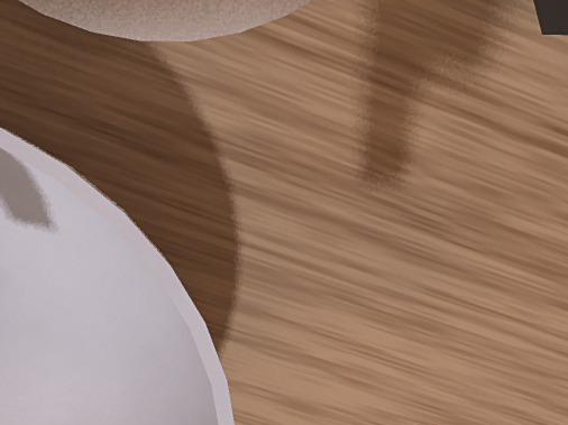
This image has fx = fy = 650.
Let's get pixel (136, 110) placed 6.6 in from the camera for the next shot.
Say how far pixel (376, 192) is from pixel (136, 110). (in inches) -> 2.3
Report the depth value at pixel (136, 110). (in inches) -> 5.7
